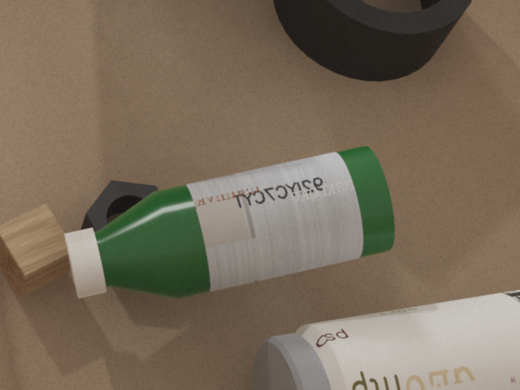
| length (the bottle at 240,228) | 5.7 inches. |
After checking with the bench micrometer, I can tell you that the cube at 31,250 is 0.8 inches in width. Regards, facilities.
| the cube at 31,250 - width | 0.8 inches. |
